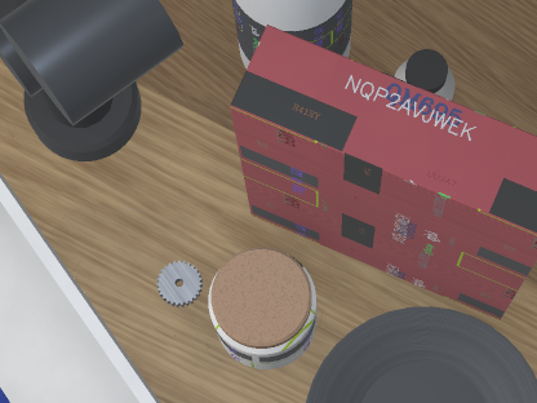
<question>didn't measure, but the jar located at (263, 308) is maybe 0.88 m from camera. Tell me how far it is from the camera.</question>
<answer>Relative to the camera, the jar located at (263, 308) sits at a depth of 1.213 m.</answer>
